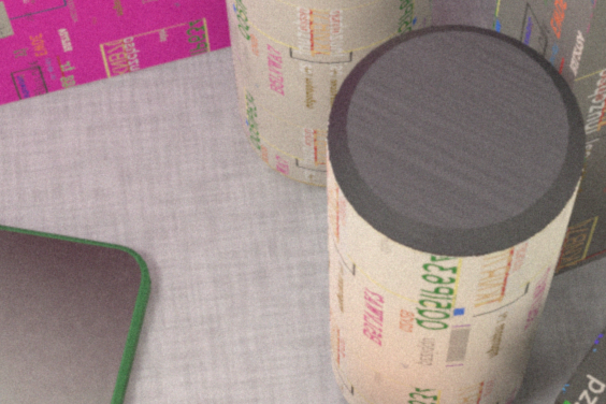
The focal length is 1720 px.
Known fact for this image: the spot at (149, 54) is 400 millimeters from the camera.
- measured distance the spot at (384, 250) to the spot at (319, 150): 96 millimeters.
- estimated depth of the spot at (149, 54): 400 millimeters.
